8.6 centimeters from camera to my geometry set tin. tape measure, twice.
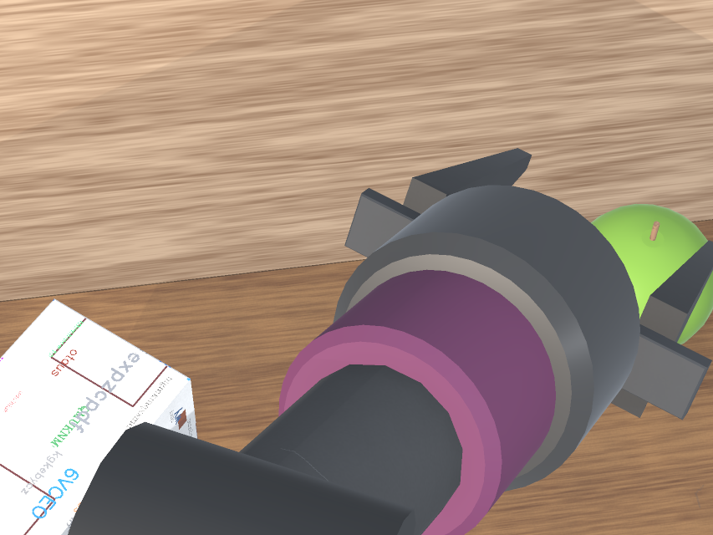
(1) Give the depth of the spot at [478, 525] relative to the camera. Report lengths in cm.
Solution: Its depth is about 67.8 centimeters.
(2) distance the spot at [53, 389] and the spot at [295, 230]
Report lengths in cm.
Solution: Around 39.9 centimeters.
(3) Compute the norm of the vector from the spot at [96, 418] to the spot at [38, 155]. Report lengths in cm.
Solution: About 33.1 centimeters, straight-line.
